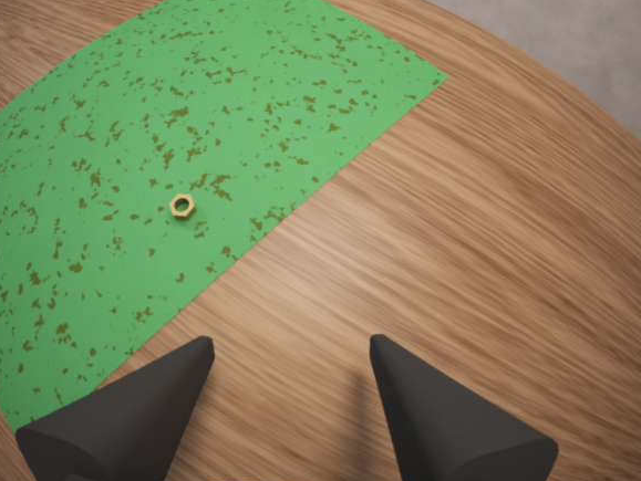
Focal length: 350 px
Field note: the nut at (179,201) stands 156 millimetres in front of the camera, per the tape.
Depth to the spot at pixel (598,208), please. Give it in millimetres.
About 188 millimetres.
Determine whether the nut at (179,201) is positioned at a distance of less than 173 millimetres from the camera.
Yep.
